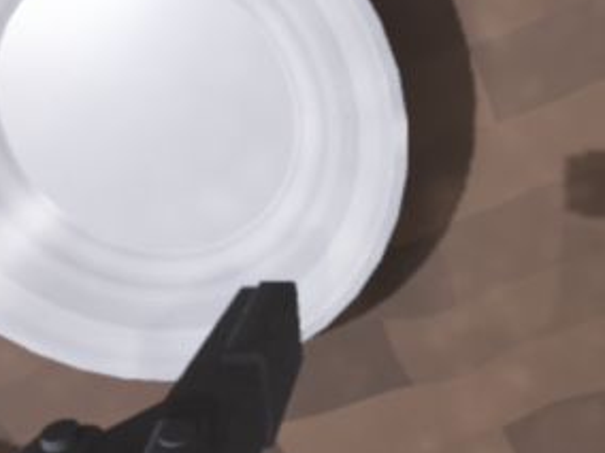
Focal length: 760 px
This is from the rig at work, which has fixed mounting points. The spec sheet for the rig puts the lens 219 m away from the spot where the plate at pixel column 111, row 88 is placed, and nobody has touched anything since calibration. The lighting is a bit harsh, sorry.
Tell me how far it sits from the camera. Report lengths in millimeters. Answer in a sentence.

About 219 mm, going by the photo. Is 219 m a typo?

